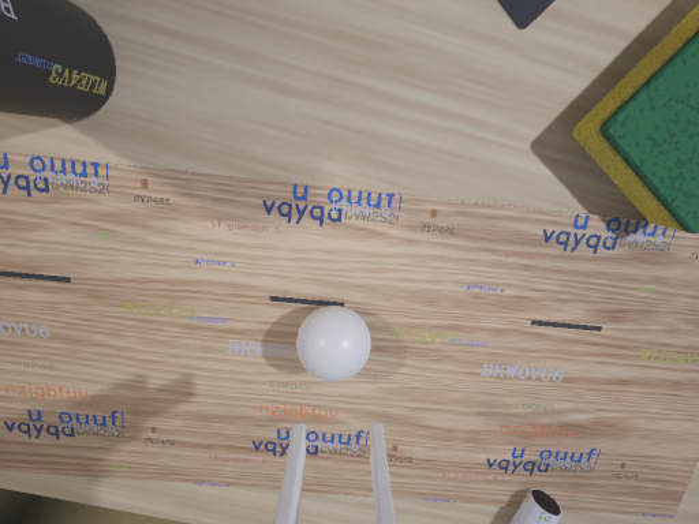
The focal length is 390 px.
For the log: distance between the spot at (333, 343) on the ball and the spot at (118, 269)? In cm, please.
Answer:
Just about 12.9cm.
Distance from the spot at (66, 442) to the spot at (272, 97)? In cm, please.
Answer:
They're about 24.9cm apart.
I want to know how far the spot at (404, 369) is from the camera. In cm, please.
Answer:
23.6cm or so.
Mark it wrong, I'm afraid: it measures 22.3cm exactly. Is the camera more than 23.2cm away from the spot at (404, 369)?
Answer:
No.
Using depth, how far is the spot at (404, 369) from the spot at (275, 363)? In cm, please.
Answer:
I get 7.5cm.
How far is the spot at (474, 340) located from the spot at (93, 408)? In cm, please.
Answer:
I get 22.5cm.
